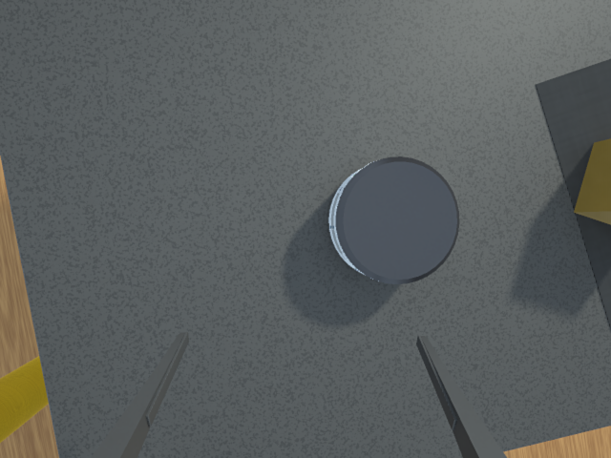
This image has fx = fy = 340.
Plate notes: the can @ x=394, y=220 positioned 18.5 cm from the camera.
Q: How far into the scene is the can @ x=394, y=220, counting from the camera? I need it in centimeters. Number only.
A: 18.5
